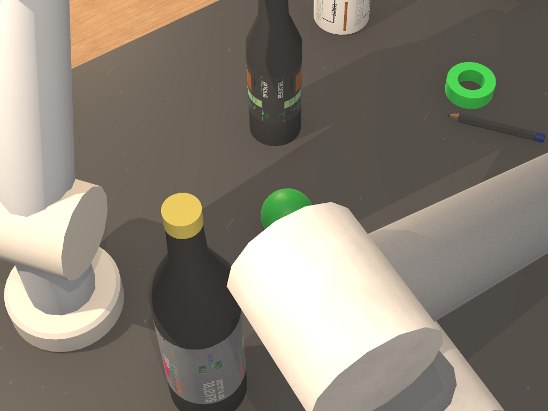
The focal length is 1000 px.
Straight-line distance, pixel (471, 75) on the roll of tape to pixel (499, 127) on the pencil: 8 cm.
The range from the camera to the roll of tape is 120 cm.
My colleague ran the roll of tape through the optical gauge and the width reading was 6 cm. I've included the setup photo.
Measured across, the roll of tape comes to 6 cm.
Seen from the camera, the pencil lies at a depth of 123 cm.
